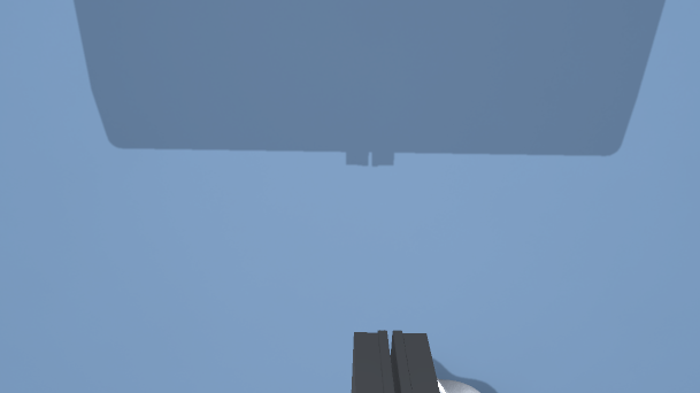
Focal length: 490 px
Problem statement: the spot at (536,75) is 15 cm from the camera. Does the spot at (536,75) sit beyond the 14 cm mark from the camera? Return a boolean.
True
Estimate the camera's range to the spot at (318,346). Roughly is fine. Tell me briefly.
20 cm from the camera.
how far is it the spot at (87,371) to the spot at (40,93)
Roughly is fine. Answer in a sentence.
I get 11 cm.
